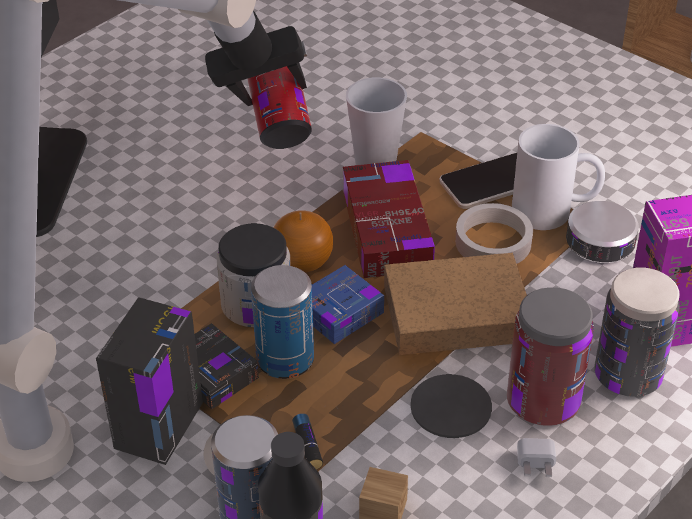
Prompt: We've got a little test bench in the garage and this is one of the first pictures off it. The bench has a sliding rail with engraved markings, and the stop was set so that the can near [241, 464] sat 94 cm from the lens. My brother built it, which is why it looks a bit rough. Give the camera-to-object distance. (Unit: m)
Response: 0.94m.

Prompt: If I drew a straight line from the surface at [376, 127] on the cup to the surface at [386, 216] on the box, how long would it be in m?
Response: Approx. 0.1m.

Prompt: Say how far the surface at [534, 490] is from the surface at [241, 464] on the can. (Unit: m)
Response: Approx. 0.24m.

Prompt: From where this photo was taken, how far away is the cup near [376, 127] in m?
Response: Approx. 1.27m.

